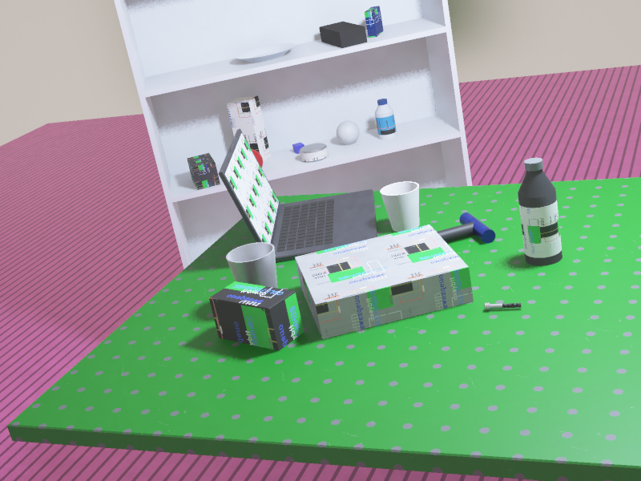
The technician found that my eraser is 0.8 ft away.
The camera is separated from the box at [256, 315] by 4.8 ft.
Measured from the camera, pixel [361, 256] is 5.2 ft away.
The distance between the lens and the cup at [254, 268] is 5.2 ft.
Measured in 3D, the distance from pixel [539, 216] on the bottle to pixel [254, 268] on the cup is 1.6 ft.
